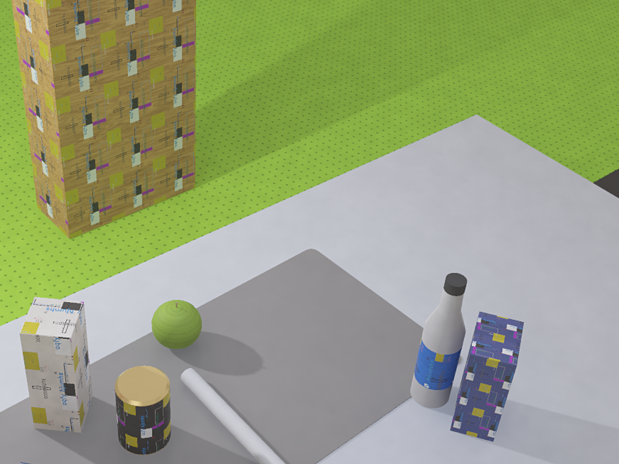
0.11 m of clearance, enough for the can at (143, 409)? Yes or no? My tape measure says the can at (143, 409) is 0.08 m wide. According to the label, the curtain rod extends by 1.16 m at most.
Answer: yes
